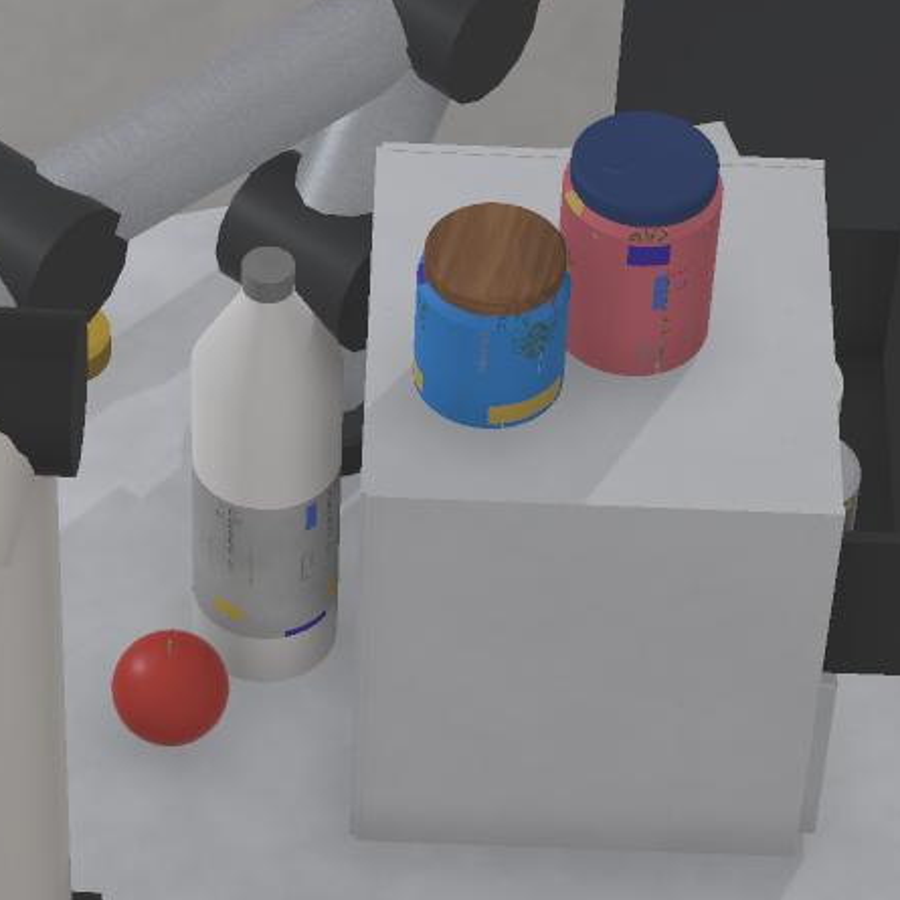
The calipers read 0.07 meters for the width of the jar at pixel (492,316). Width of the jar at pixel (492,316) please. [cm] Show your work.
Actual size = 7.0 cm (given)
No estimate is needed, so the answer is 7.0 cm.
